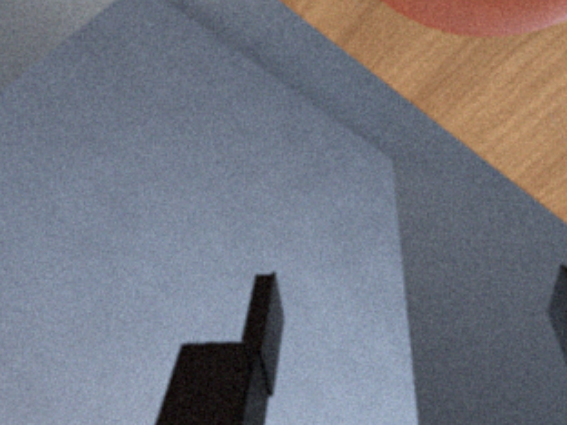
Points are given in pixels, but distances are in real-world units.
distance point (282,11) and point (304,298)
556 millimetres
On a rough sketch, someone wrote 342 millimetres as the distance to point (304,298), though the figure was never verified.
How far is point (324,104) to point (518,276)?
750 millimetres
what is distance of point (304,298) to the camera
694 millimetres
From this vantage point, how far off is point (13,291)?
494 millimetres
